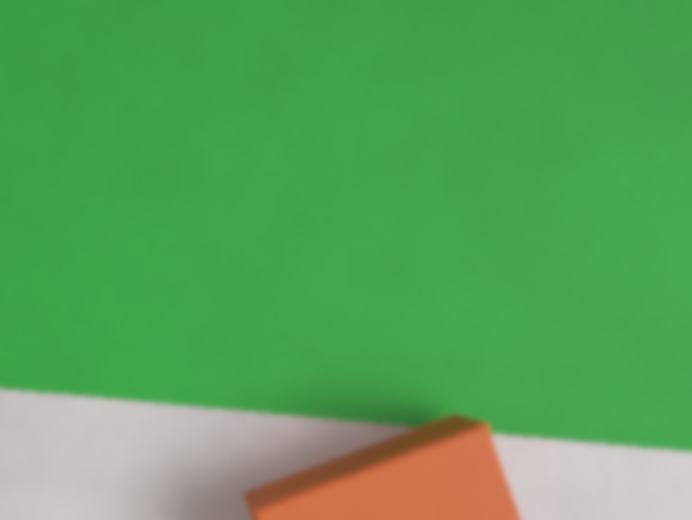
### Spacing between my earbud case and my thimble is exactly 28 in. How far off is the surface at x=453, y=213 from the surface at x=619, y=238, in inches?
1.8 in

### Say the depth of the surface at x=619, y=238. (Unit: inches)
12.1 in

